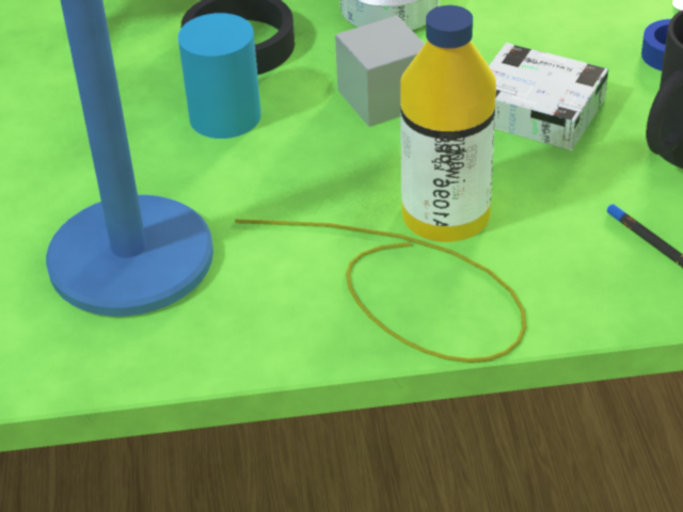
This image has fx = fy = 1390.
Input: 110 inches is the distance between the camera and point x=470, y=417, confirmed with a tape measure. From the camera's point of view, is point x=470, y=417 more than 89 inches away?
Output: yes
